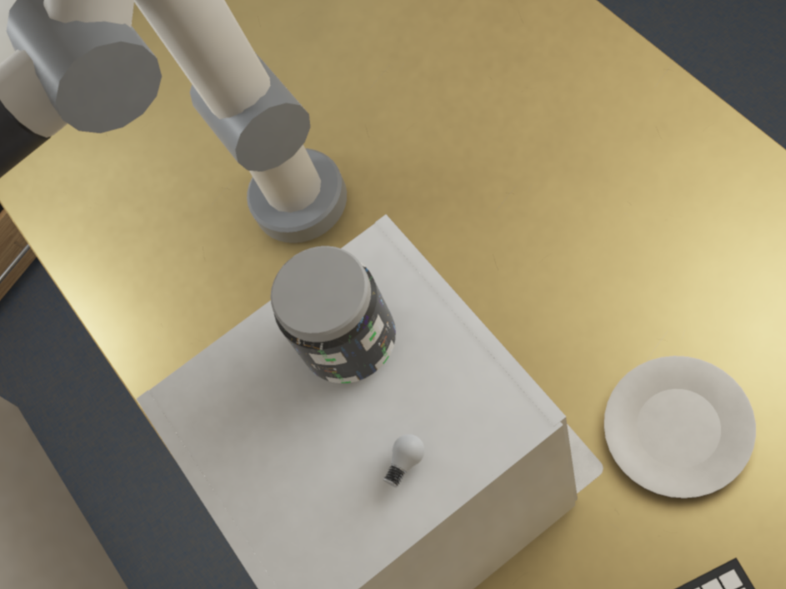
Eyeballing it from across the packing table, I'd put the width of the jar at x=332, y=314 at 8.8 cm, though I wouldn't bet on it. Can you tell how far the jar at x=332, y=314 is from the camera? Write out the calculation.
Physical size ≈ 8.0 cm
Edges: (286, 338), (379, 291)
Apparent size = sqrt((379 - 286)^2 + (338 - 291)^2) = 104 px
Focal length ≈ 1010 px
Distance = focal length * physical size / apparent size = 1010 * 8.0 / 104 = 77.7 cm
